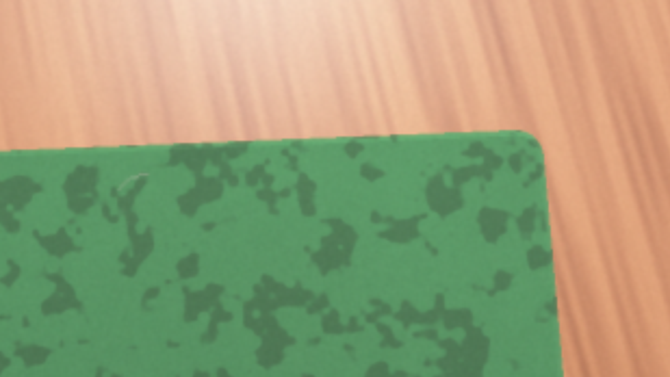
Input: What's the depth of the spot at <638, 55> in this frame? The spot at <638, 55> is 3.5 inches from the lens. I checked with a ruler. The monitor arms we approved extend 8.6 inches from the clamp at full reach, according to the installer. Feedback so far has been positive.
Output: 3.5 inches
